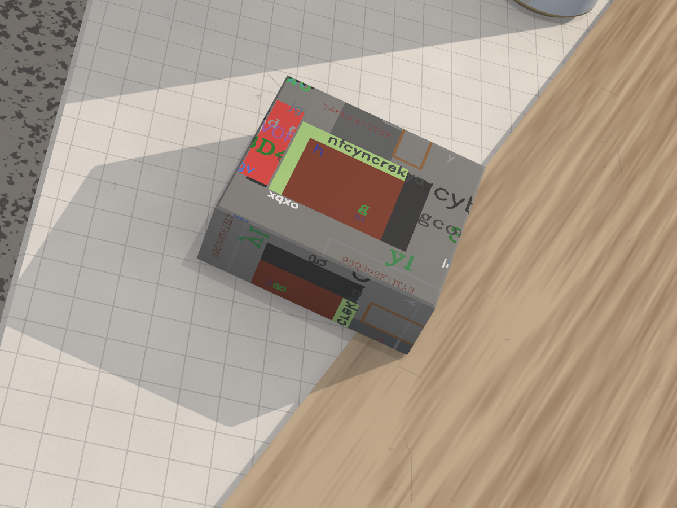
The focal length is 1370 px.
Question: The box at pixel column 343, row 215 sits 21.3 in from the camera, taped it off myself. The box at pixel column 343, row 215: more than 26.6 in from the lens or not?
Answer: no

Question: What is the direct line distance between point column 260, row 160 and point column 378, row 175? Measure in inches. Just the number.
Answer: 2

